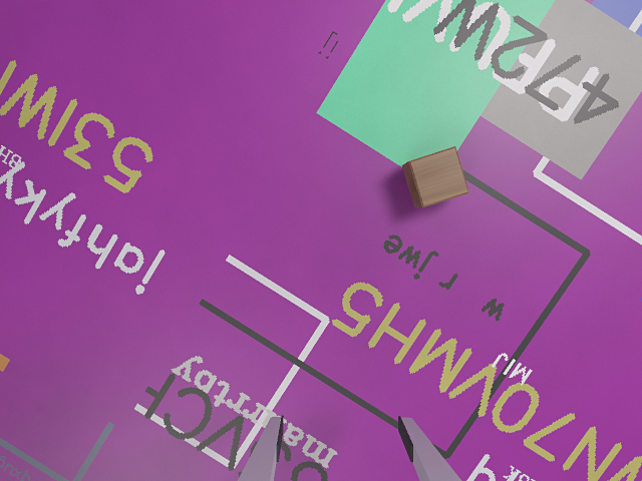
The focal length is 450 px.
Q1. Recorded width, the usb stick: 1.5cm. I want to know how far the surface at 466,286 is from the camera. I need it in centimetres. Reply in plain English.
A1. The camera sees the surface at 466,286 at a depth of 20.5cm.

